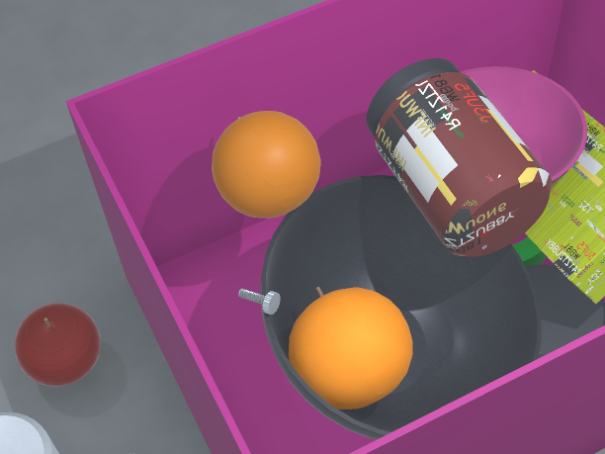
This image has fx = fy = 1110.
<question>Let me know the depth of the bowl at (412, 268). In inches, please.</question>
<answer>32.3 inches</answer>
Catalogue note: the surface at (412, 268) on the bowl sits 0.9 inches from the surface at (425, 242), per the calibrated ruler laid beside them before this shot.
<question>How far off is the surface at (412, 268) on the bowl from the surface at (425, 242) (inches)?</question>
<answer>0.9 inches</answer>
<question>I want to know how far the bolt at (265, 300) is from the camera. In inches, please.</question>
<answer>28.9 inches</answer>
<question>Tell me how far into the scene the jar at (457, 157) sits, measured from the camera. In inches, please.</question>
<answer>28.2 inches</answer>
